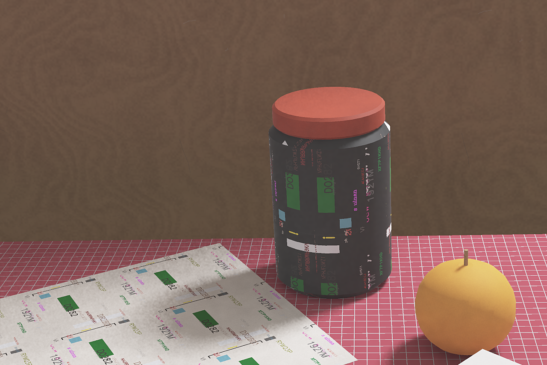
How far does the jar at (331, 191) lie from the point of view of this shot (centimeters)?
68.9 cm.

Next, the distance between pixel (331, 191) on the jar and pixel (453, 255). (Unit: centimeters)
14.1 cm.

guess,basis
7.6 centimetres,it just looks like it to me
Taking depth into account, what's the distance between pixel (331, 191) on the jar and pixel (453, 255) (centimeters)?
14.1 cm.

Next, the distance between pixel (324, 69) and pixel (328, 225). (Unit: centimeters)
23.3 cm.

